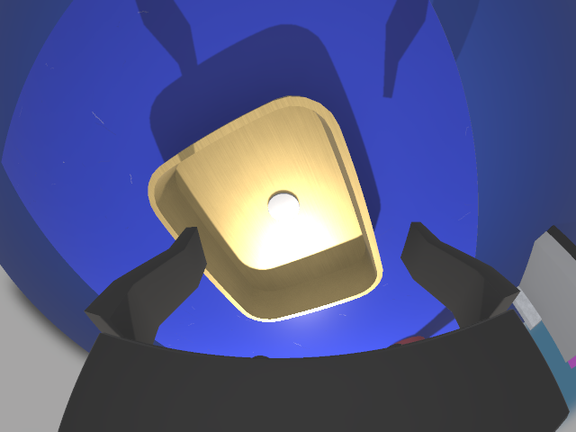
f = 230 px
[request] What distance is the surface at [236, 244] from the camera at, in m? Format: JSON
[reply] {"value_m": 0.189}
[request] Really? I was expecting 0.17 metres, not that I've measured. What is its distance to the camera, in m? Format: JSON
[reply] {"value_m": 0.189}
